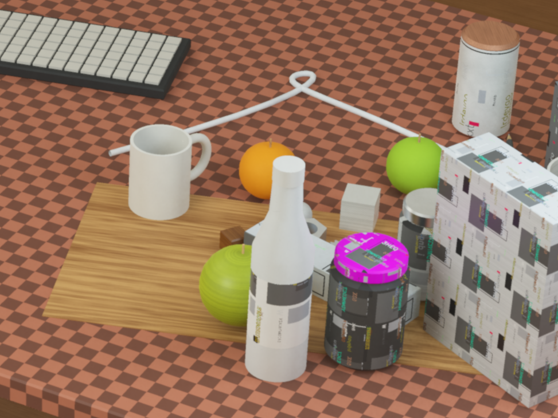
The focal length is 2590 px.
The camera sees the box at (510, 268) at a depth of 2.46 metres.
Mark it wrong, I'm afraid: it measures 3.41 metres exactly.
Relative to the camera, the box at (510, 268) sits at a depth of 3.41 metres.
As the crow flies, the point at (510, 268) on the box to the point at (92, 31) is 1.09 metres.
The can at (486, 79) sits 4 metres from the camera.
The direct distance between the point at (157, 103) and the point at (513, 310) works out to 0.89 metres.
